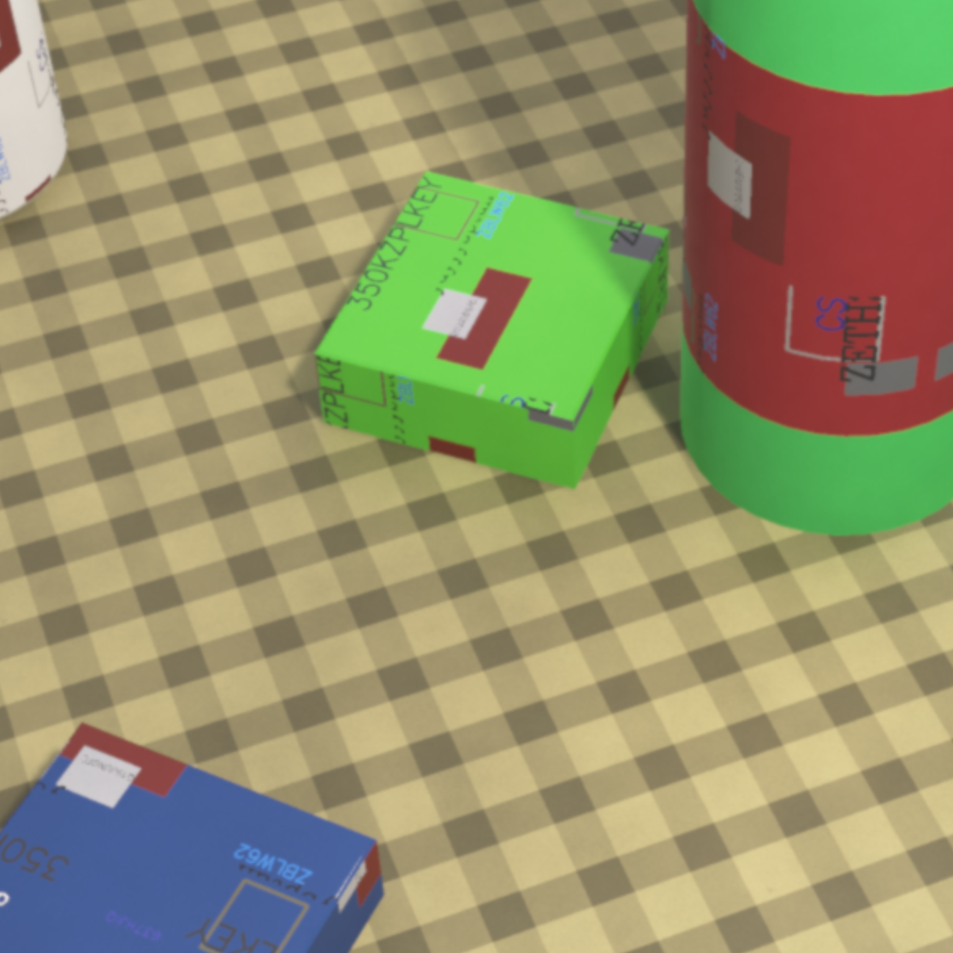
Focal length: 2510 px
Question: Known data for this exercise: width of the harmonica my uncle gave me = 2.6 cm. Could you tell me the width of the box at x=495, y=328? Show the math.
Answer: Depth ≈ 71.0 cm
Endpoints: (354, 288), (635, 363)
Size in the image = √((635 - 354)² + (363 - 288)²) = 291 px
Real size = depth × size in the image / focal length = 71.0 × 291 / 2510 = 8.2 cm
